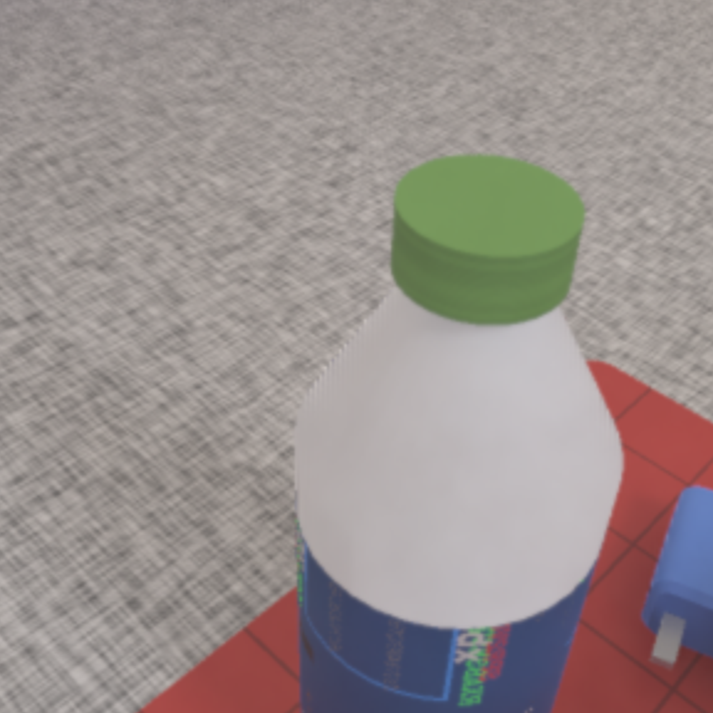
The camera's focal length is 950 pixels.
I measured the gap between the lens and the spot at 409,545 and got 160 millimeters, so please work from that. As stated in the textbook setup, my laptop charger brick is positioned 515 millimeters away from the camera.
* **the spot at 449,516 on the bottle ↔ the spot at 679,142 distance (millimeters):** 436
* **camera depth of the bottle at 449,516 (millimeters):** 157
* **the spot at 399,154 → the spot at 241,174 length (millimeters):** 86
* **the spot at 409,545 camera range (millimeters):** 160
